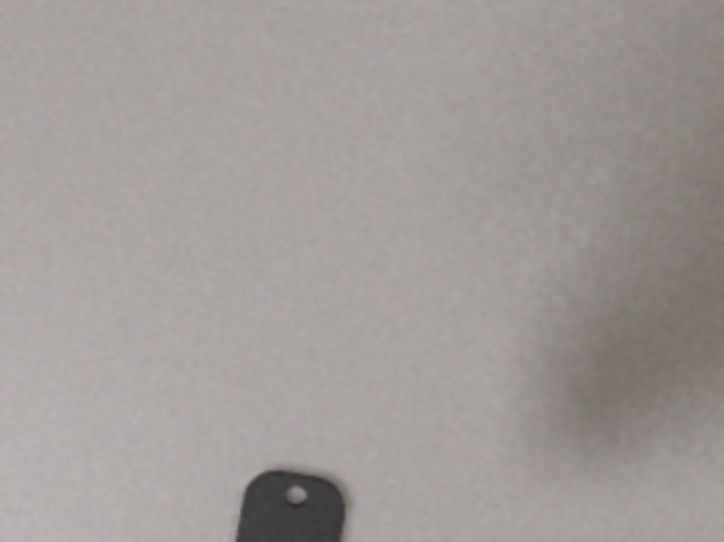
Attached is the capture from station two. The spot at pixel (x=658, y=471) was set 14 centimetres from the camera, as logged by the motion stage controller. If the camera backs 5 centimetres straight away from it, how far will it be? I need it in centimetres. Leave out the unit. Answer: 19
